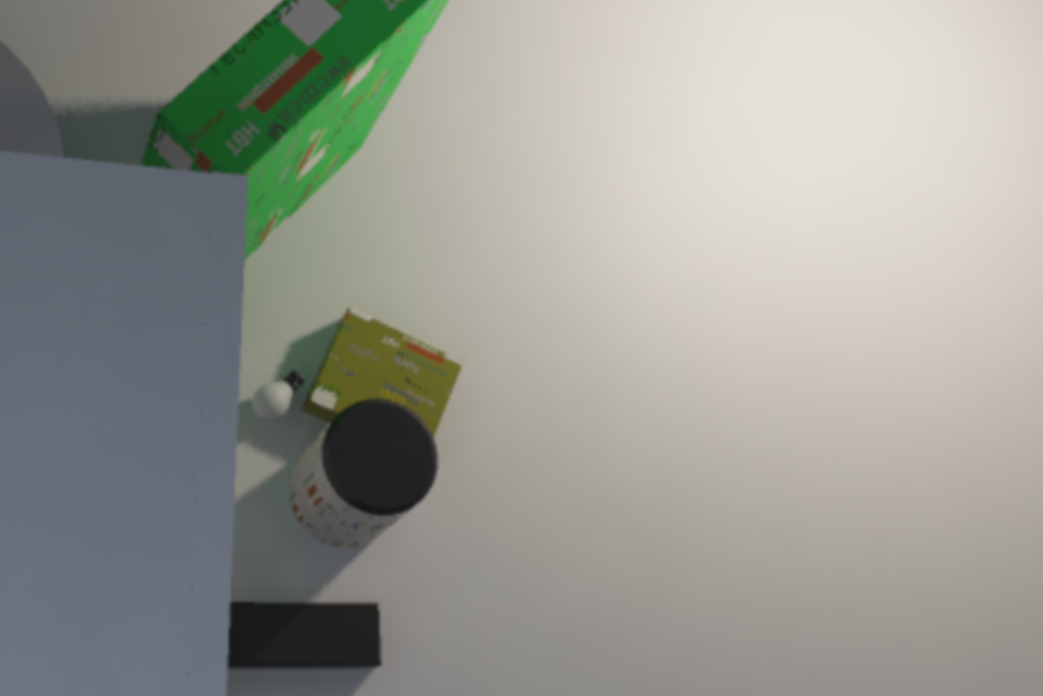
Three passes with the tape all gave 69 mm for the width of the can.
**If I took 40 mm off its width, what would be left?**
29 mm

